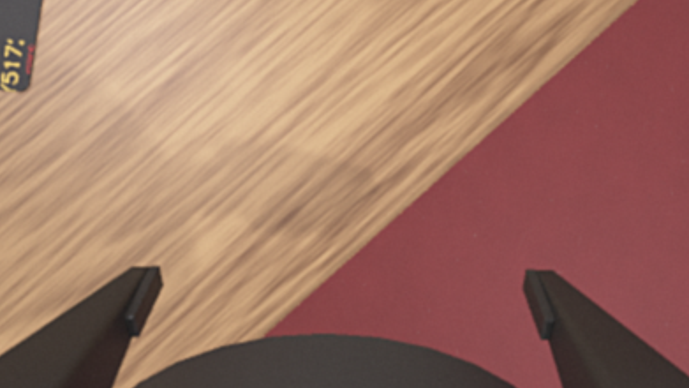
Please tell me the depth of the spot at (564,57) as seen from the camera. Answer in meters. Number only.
0.175

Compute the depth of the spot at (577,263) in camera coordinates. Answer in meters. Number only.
1.043

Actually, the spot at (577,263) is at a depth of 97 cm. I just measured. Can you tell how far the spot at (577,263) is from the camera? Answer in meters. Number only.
0.97

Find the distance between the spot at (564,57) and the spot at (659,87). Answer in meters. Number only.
0.959

